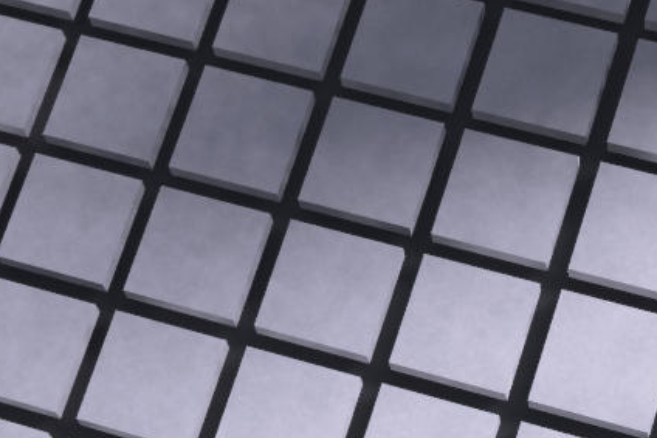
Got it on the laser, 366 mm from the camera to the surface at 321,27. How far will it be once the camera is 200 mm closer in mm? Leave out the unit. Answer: 166
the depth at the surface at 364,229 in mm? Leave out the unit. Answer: 357
